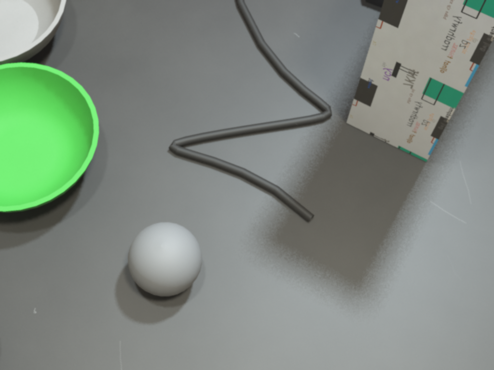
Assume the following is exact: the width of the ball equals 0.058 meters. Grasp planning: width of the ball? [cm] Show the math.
Real size ≈ 5.8 cm, as given
Answer: 5.8 cm
